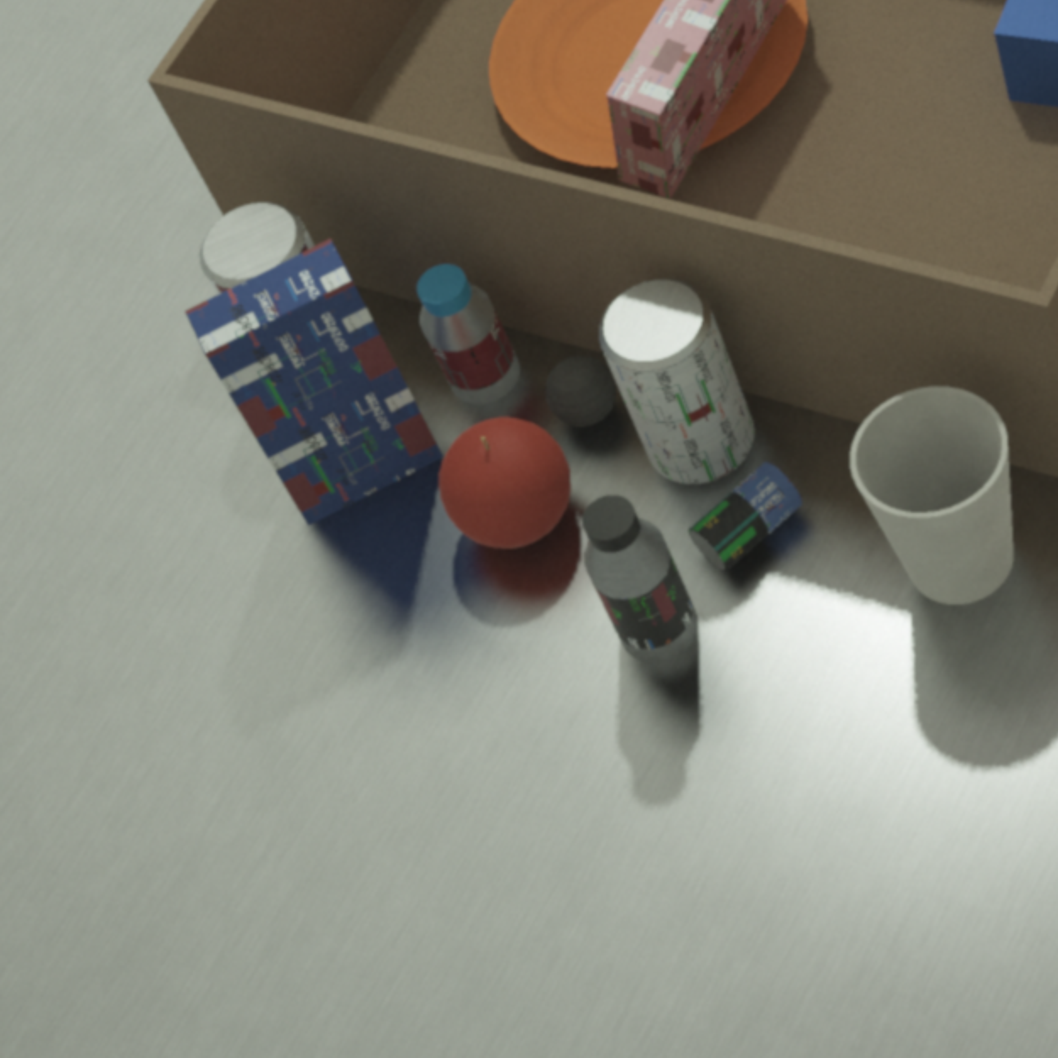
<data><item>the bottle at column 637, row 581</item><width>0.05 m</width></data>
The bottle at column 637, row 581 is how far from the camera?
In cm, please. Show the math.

True span = 5.0 cm (your figure)
Opposite edges: (597, 594), (673, 561)
Span in pixels = √((673 − 597)² + (594 − 561)²) = 83 px
Focal length ≈ 3110 px
Distance = focal length × true span ÷ span in pixels = 3110 × 5.0 ÷ 83 = 187.3 cm
